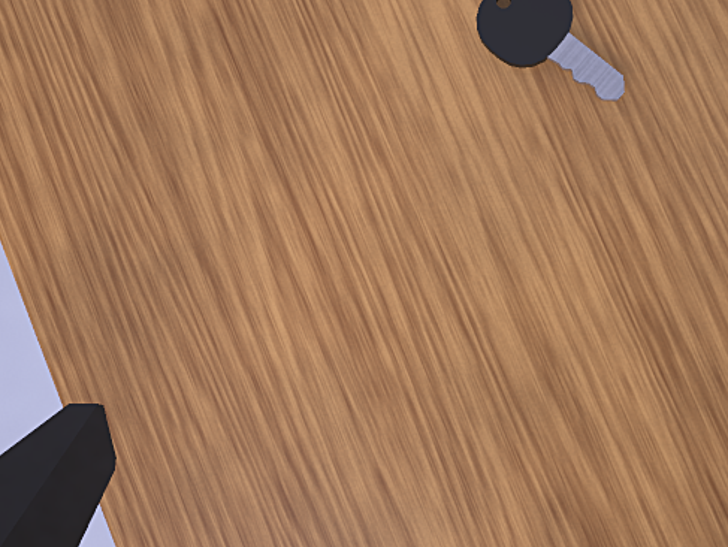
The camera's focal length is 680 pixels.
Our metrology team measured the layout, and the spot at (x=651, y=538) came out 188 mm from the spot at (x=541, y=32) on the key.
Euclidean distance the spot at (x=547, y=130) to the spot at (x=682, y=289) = 75 mm.
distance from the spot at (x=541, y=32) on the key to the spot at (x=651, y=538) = 188 mm.
